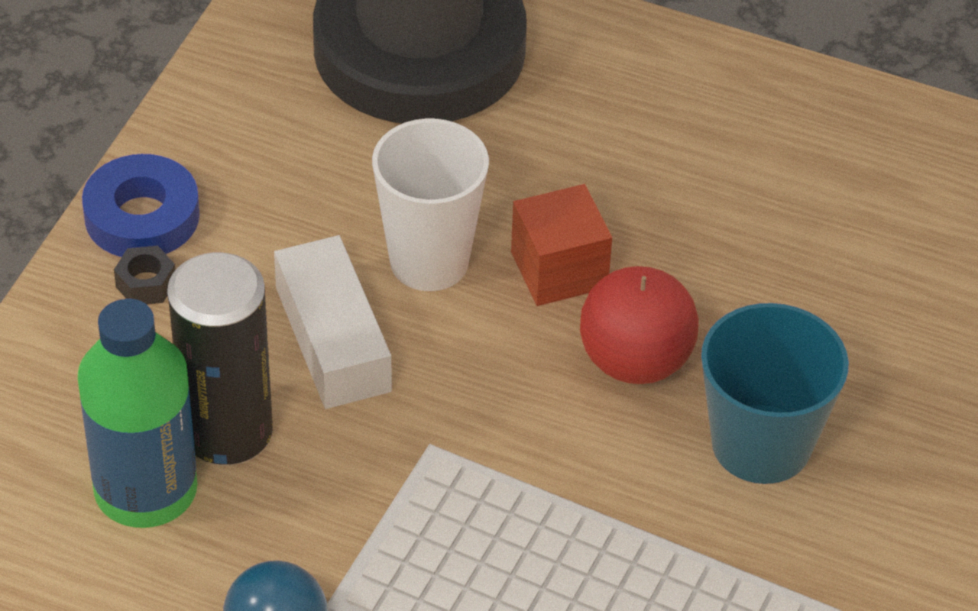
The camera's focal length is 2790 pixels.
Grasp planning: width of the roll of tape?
About 0.07 meters across.
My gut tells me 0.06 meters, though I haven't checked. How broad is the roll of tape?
0.07 meters or so.
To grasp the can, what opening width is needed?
Roughly 0.05 meters.
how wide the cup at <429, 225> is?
Close to 0.06 meters.
